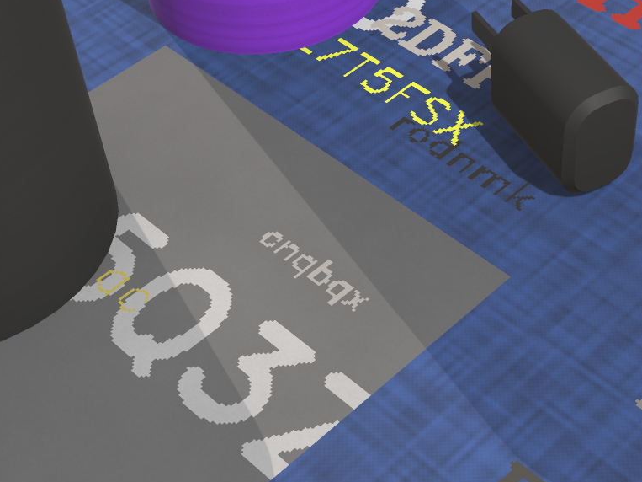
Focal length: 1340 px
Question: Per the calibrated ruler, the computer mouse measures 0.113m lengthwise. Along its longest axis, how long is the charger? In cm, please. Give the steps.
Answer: Distance from the camera: about 35.1 cm
Edge pixels: (503, 29), (625, 168)
Size in pixels = sqrt((625 - 503)^2 + (168 - 29)^2) = 185 px
Physical size = distance from the camera * size in pixels / focal length = 35.1 * 185 / 1340 = 4.8 cm
